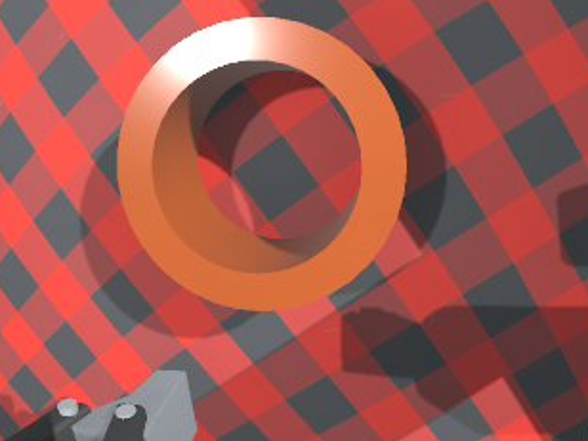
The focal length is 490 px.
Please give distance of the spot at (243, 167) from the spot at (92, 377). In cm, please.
15.5cm
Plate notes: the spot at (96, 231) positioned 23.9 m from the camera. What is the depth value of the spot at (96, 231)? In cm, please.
Roughly 23.9cm. The 23.9 m figure must have the wrong number or unit.
